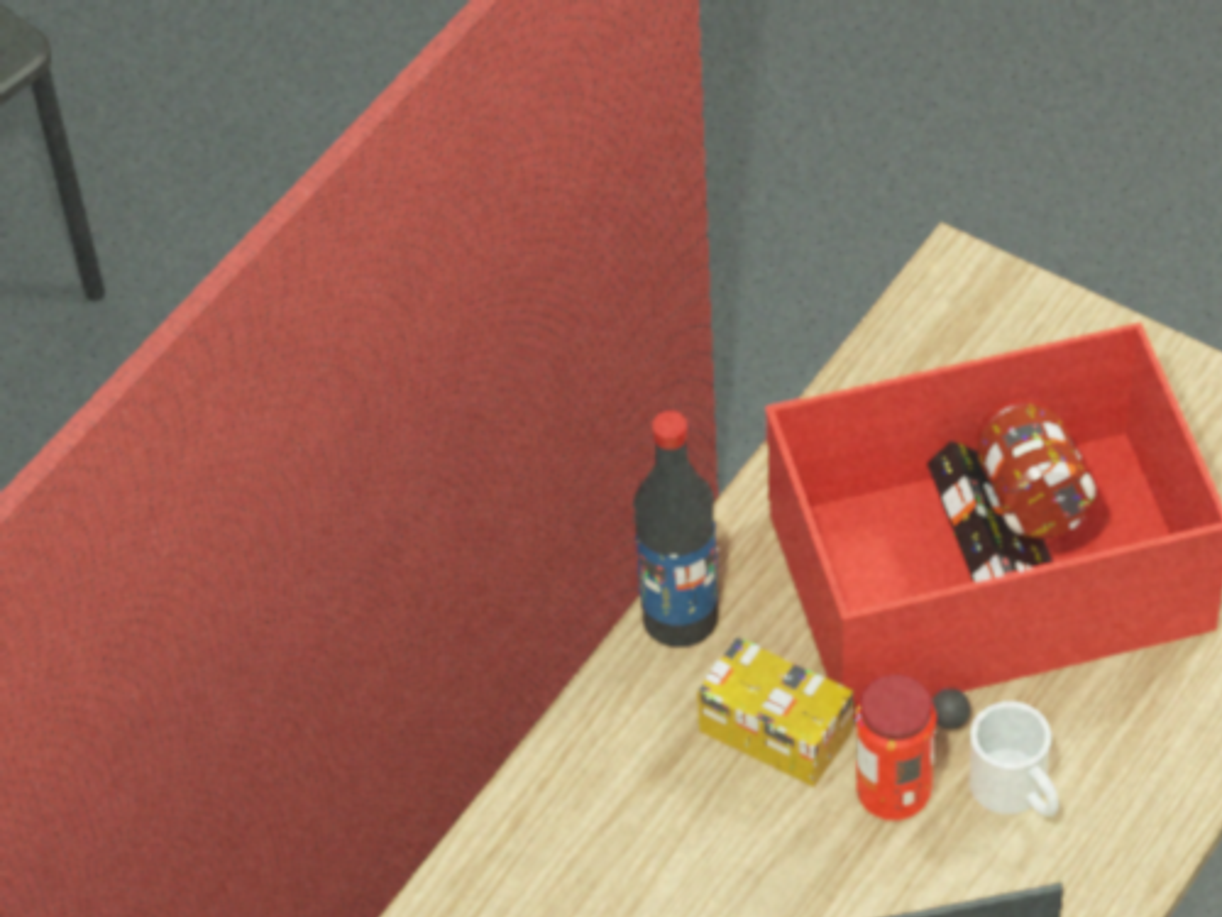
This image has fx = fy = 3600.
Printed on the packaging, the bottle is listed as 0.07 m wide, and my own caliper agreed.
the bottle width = 0.07 m
